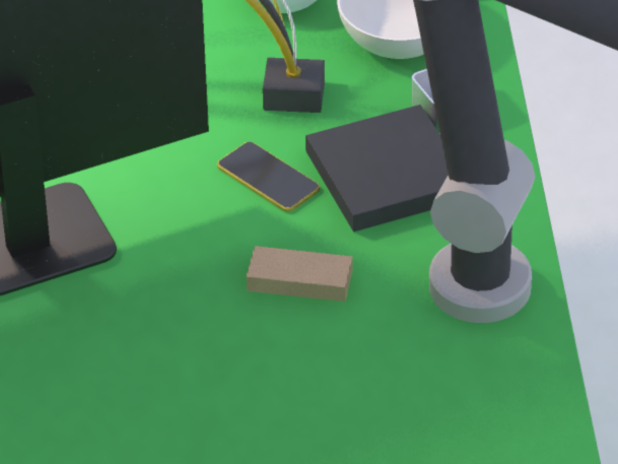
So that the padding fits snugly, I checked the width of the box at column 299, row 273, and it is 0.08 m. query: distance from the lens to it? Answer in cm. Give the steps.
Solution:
Real size = 8.0 cm (from the question)
Opposite edges: (297, 296), (302, 250)
Apparent size = sqrt((302 - 297)^2 + (296 - 250)^2) = 46 px
Focal length ≈ 2900 px
Distance = focal length * real size / apparent size = 2900 * 8.0 / 46 = 504.3 cm
